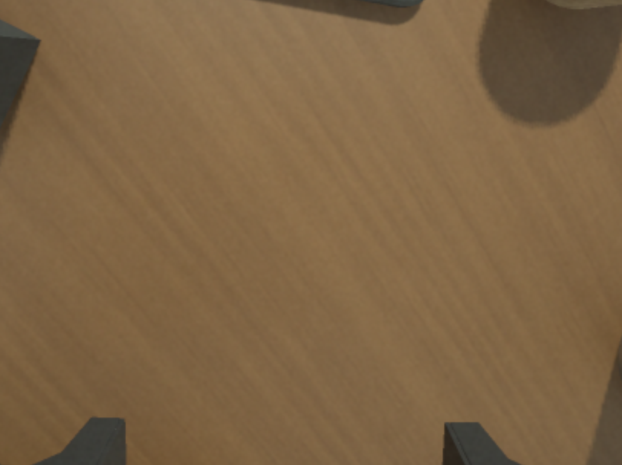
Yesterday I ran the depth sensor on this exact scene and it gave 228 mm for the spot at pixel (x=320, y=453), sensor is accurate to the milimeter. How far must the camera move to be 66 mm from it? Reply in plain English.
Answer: That comes to 162 mm.
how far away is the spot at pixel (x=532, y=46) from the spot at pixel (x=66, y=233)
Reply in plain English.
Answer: 171 mm
